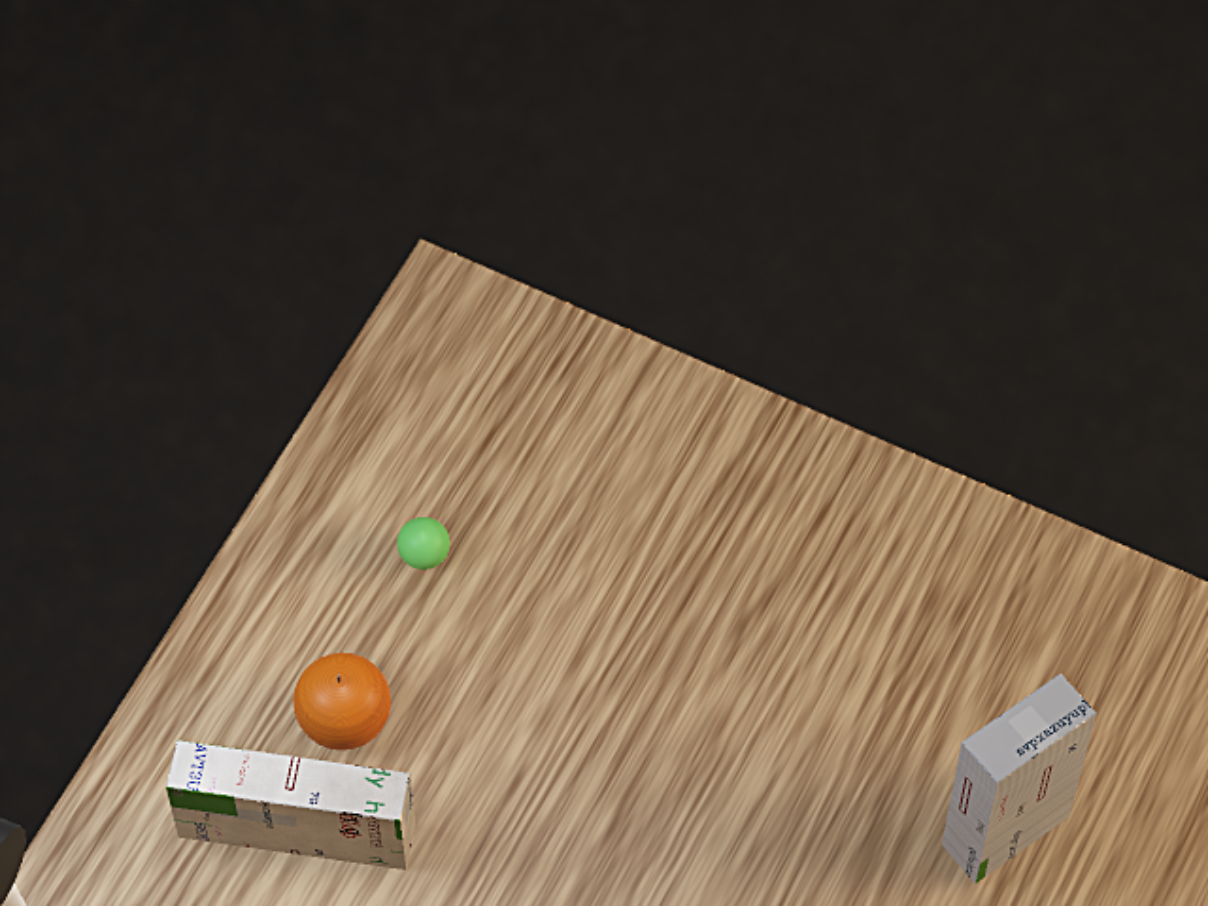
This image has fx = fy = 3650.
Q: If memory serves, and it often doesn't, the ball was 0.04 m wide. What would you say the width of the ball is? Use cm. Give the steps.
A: Depth ≈ 272.3 cm
Endpoints: (397, 543), (448, 543)
Apparent size = 448 - 397 = 51 px
Physical size = depth * apparent size / focal length = 272.3 * 51 / 3650 = 3.8 cm
